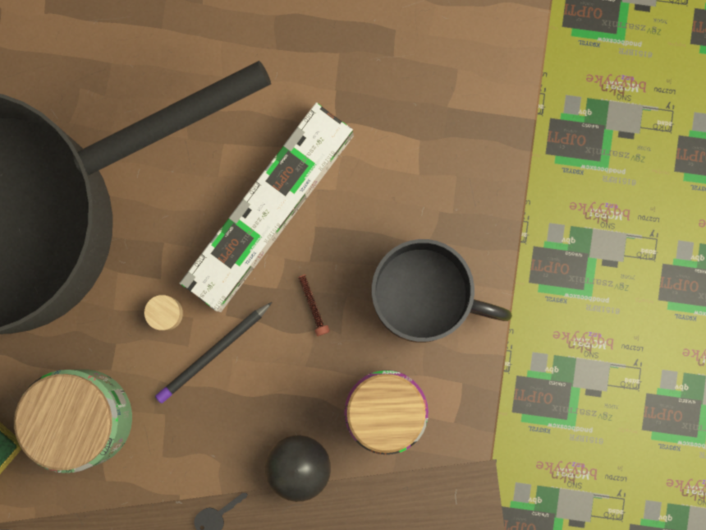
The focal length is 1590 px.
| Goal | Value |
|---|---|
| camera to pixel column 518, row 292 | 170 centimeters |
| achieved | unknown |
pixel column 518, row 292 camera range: 233 centimeters
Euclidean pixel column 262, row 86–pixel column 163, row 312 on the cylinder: 23 centimeters
